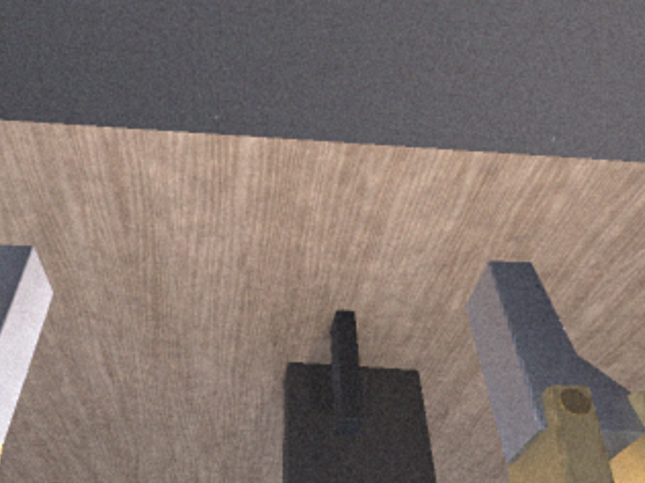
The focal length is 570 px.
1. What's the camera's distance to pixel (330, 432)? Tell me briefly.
About 1836 millimetres.
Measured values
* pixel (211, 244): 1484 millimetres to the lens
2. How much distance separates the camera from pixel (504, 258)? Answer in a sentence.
The depth is 1574 millimetres.
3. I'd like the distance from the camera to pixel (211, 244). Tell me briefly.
1484 millimetres, going by the figure you gave.
